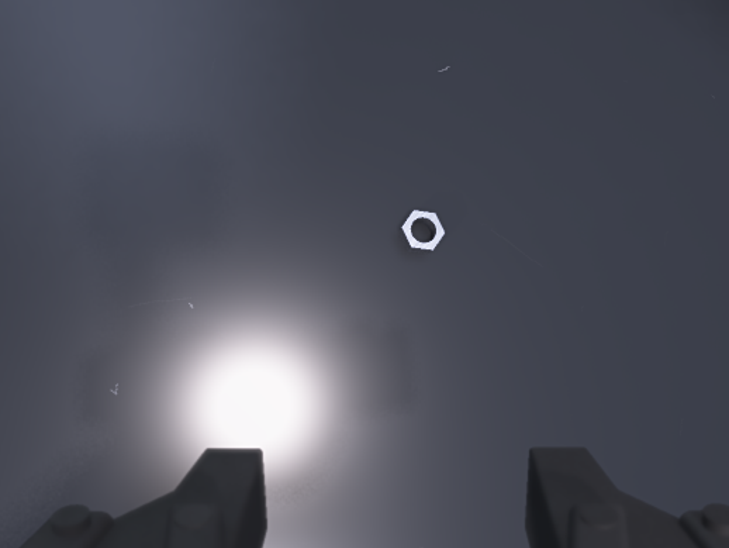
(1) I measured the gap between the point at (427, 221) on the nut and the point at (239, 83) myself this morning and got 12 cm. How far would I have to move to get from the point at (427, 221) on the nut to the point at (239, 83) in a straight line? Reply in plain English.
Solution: The point at (427, 221) on the nut and the point at (239, 83) are 12 cm apart.
